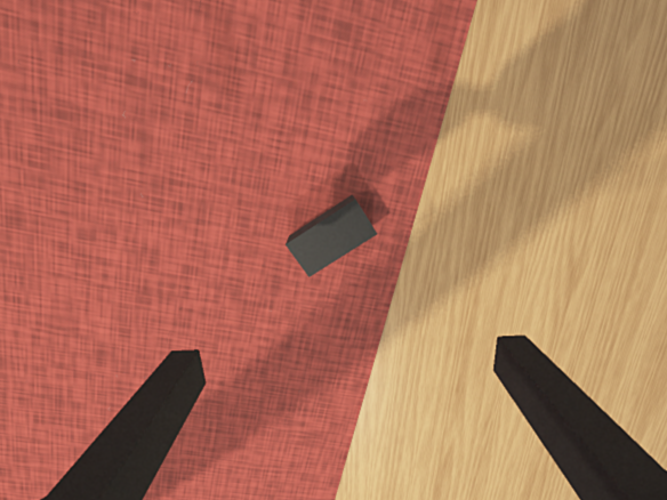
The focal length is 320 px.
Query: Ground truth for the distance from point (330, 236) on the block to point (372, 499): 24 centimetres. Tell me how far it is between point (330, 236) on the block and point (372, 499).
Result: You said it's 24 centimetres.
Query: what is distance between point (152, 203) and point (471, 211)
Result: 20 centimetres
